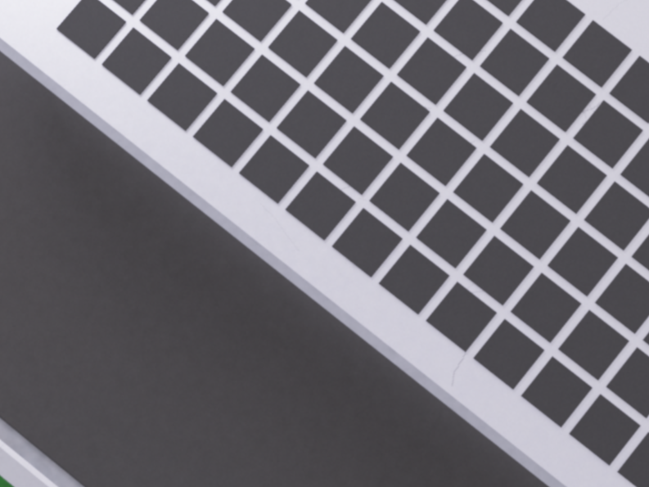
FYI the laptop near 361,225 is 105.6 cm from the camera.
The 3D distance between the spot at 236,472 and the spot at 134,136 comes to 23.5 cm.
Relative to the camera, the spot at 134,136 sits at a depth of 106.5 cm.
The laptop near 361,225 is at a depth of 105.6 cm.
